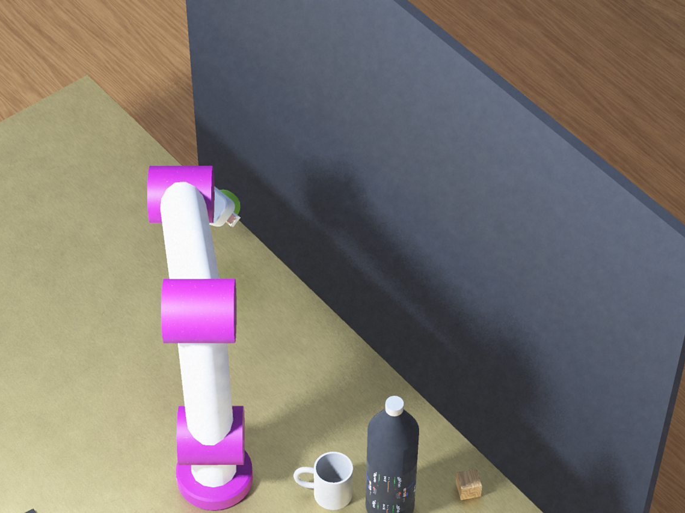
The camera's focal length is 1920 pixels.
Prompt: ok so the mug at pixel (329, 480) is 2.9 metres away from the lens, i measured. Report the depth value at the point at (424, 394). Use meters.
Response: 3.6 metres.

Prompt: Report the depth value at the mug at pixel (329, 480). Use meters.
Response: 2.9 metres.

